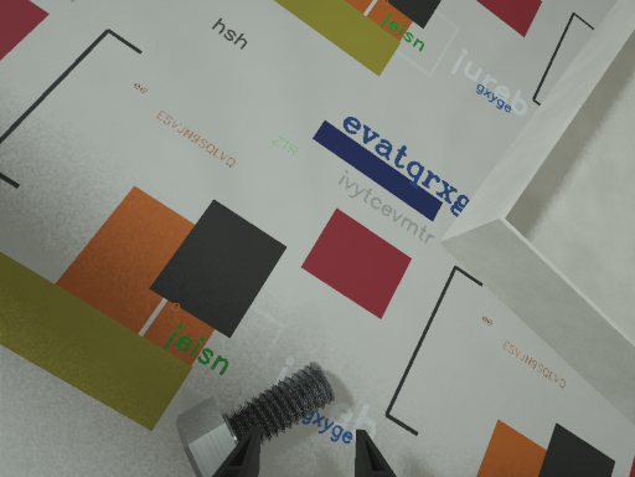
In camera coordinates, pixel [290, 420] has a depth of 7.3 inches.
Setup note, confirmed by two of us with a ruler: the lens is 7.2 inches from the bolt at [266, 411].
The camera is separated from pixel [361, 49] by 10.3 inches.
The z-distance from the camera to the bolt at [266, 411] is 7.2 inches.
